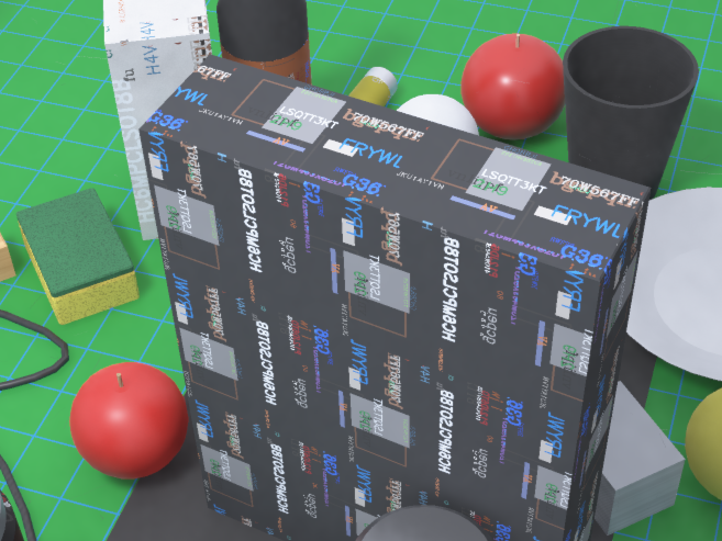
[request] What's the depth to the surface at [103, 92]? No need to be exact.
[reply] The surface at [103, 92] sits about 43 in away.
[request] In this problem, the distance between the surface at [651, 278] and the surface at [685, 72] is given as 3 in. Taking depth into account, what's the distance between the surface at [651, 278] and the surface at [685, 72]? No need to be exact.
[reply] That's given as 3 in.
